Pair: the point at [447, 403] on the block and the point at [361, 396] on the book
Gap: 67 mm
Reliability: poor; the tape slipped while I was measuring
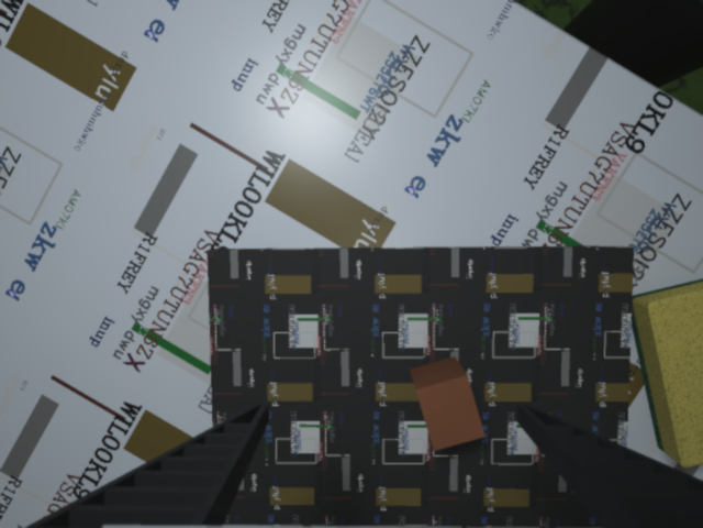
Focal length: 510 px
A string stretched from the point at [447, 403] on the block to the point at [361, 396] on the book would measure 59 mm.
